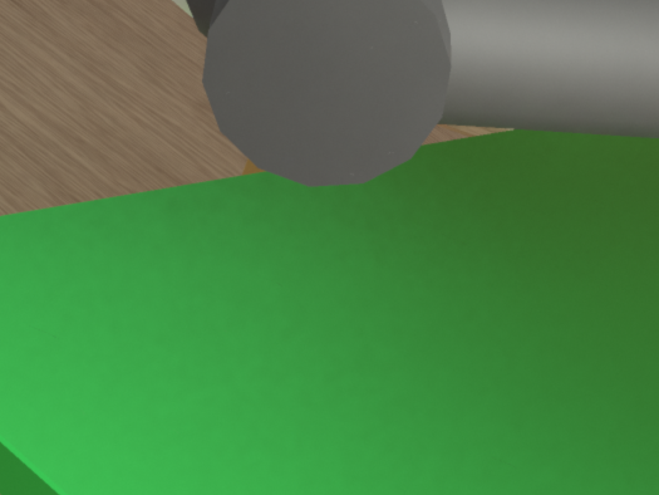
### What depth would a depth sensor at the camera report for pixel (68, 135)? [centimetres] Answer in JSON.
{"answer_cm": 307.6}

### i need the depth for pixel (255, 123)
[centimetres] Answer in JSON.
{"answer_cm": 91.6}

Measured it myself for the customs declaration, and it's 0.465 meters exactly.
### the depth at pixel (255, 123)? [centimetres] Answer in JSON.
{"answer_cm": 46.5}

